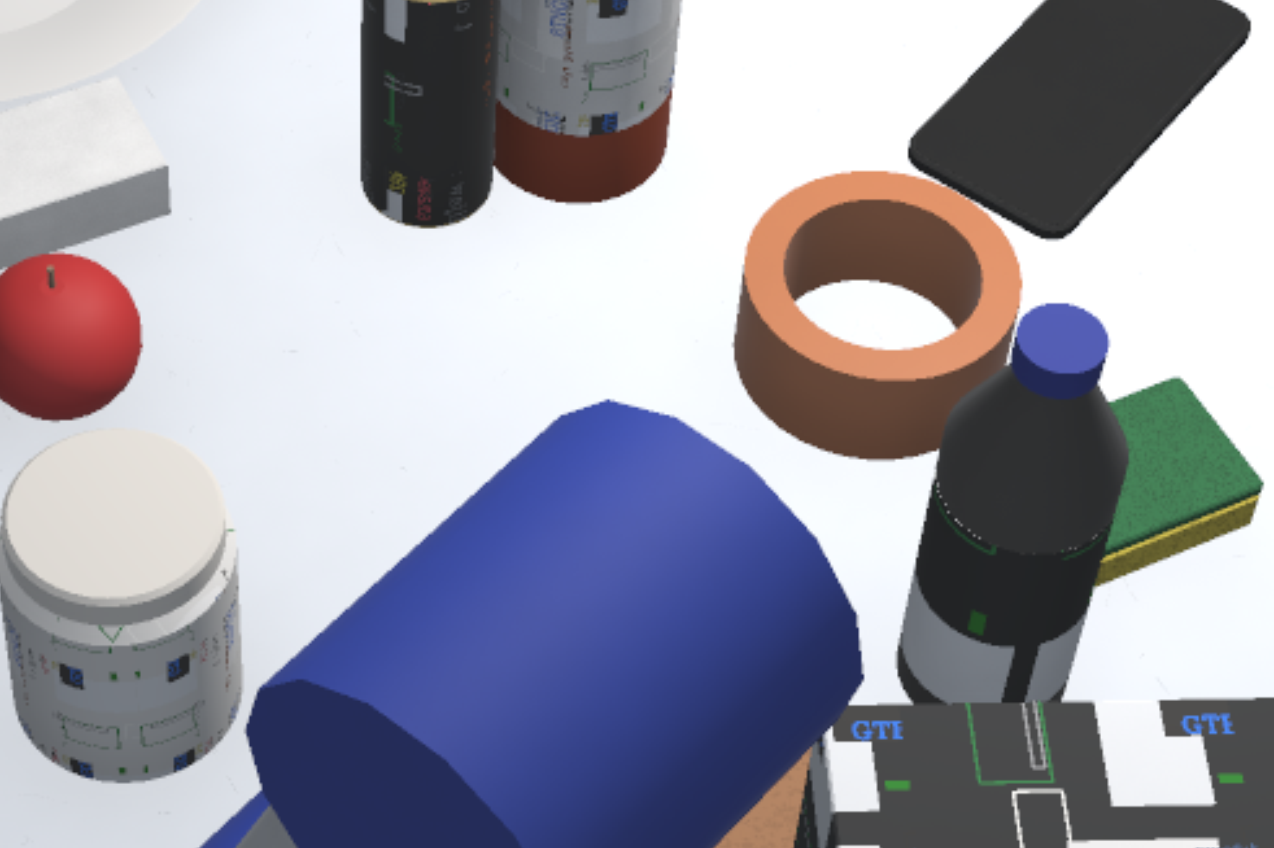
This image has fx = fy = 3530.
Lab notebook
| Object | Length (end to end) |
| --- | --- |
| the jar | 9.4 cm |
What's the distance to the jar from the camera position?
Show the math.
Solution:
True size ≈ 9.4 cm (as stated)
Opposite edges: (105, 428), (135, 782)
Apparent size = √((135 - 105)² + (782 - 428)²) = 355 px
Distance from the camera = focal length · true size / apparent size = 3530 · 9.4 / 355 = 93.5 cm
